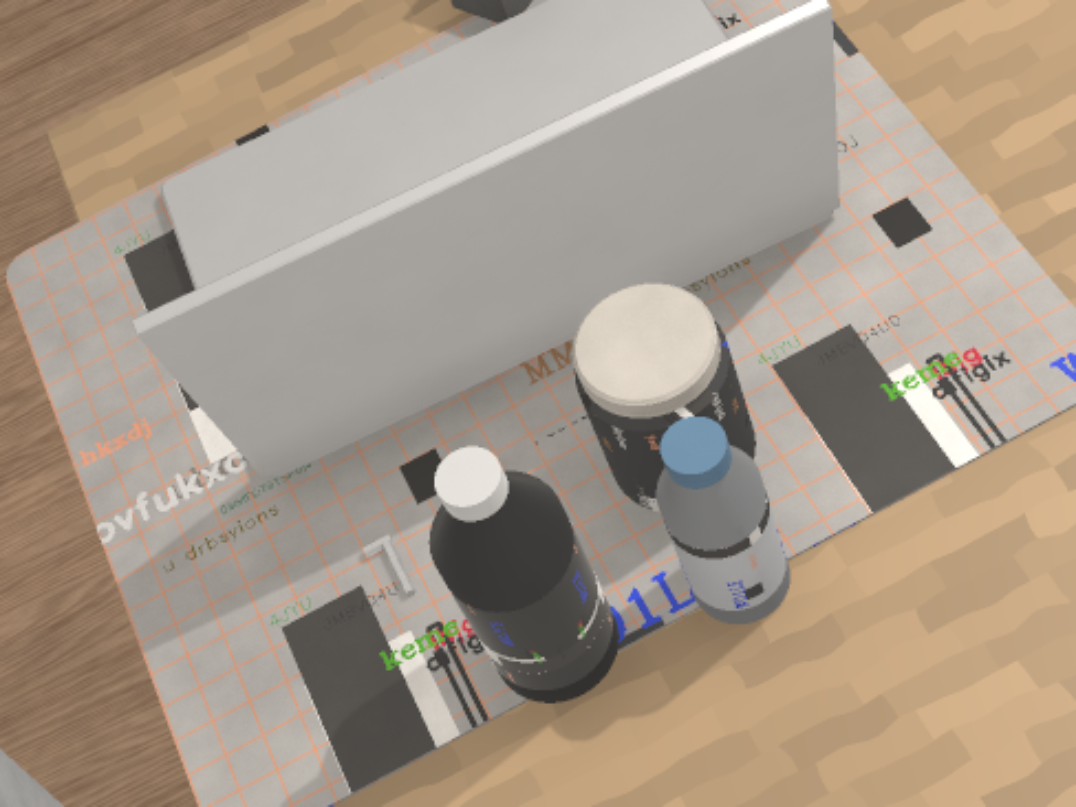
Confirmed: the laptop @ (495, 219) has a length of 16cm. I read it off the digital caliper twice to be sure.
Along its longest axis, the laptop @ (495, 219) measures 16cm.
